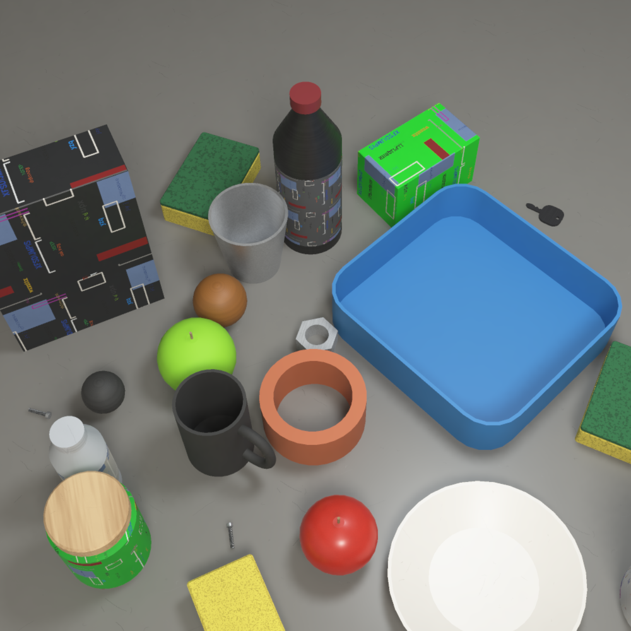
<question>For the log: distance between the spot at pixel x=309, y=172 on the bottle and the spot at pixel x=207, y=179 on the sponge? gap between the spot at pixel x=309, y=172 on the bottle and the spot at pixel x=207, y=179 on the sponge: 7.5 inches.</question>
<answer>7.5 inches</answer>
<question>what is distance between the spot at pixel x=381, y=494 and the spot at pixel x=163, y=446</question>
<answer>9.3 inches</answer>
